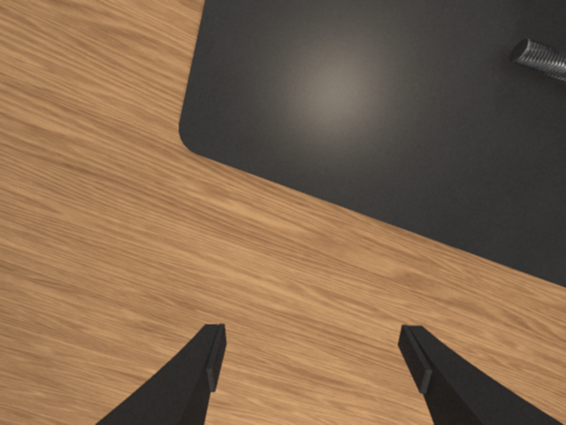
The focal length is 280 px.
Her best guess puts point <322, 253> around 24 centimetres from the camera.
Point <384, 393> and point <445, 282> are 13.7 centimetres apart.
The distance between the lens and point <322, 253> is 21.7 centimetres.
